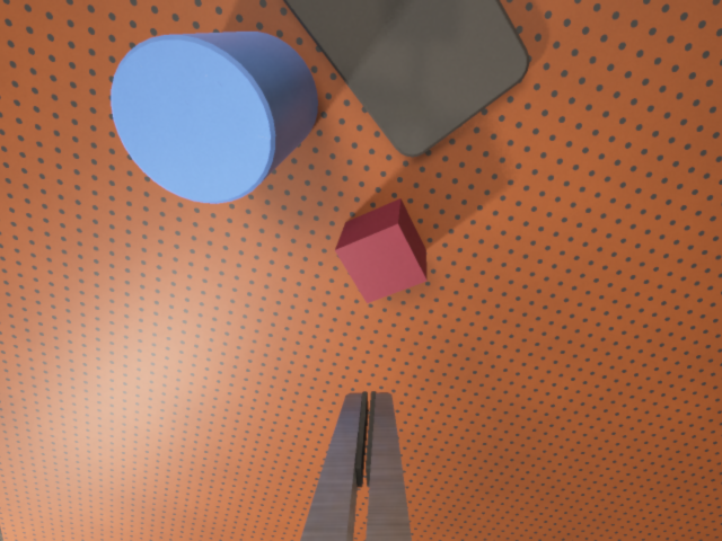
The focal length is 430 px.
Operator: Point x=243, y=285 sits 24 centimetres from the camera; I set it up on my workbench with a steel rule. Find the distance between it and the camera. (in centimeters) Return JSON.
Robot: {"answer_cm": 24}
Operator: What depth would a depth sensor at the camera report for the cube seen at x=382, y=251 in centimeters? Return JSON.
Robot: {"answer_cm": 18.5}
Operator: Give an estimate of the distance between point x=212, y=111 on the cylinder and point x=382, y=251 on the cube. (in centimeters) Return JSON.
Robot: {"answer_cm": 8.5}
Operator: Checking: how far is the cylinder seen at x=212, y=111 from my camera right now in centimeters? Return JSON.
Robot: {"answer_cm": 13}
